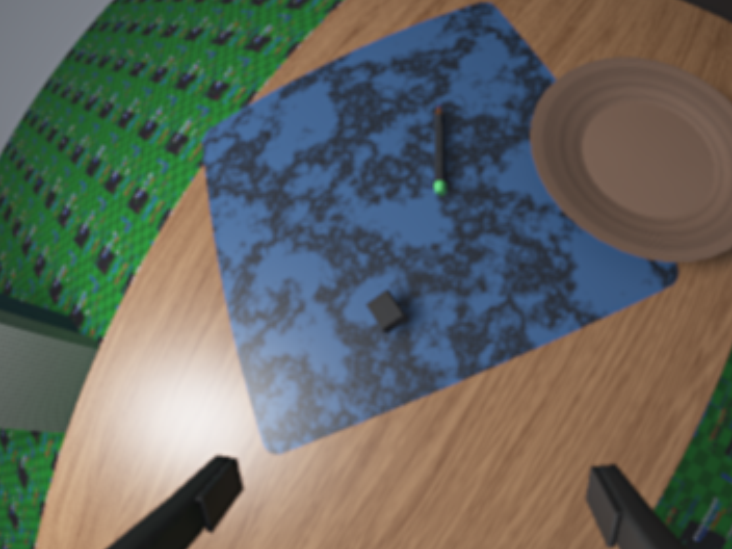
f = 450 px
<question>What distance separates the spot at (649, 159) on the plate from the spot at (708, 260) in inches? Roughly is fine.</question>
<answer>That's roughly 5 inches.</answer>
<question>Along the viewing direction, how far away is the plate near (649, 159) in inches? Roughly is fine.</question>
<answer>That's 14 inches.</answer>
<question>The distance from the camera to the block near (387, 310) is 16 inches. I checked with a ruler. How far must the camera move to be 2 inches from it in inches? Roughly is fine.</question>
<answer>That would be 14 inches.</answer>
